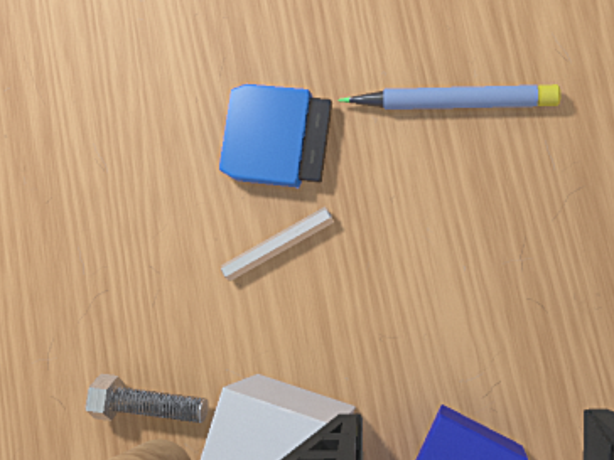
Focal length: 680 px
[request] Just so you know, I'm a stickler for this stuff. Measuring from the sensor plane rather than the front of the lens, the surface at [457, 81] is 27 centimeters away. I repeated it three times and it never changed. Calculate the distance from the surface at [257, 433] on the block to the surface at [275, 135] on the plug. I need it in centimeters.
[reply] roughly 11 centimeters
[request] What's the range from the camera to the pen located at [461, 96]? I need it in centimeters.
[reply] roughly 26 centimeters
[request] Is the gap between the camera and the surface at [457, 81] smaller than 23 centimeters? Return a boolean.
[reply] false
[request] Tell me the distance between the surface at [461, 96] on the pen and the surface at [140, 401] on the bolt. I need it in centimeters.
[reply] roughly 17 centimeters
